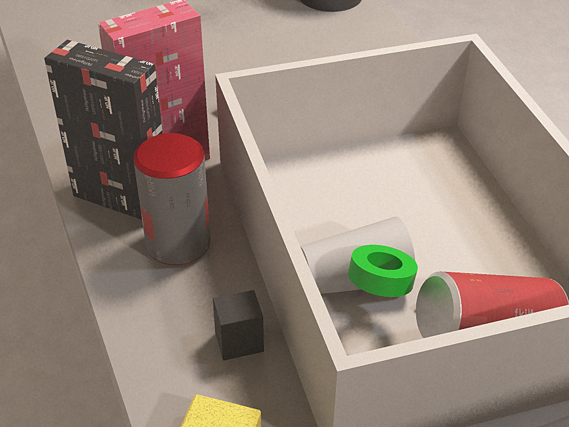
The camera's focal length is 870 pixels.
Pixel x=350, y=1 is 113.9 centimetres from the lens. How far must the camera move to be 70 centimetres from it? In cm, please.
43.9 centimetres
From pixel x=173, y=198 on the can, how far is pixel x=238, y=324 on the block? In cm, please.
12.6 centimetres
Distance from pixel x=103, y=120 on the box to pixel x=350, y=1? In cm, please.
47.6 centimetres
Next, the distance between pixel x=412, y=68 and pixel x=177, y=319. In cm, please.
35.3 centimetres
